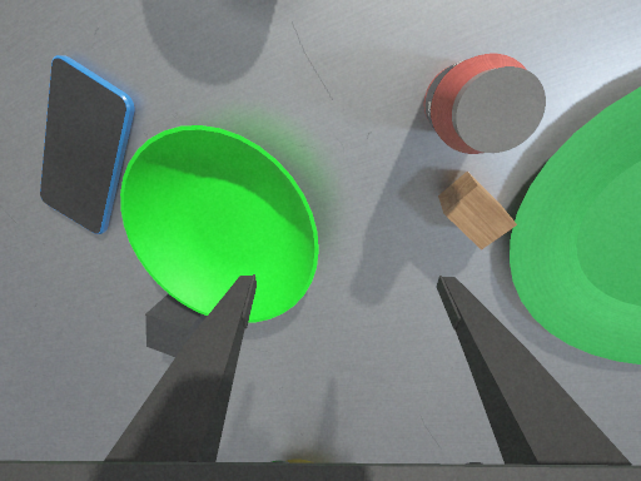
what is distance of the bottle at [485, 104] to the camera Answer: roughly 12 centimetres
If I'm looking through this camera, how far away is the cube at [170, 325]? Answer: roughly 30.2 centimetres
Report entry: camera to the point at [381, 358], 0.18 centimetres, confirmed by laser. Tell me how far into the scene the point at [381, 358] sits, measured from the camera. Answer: About 31.9 centimetres, going by the photo. Is 0.18 centimetres a typo?
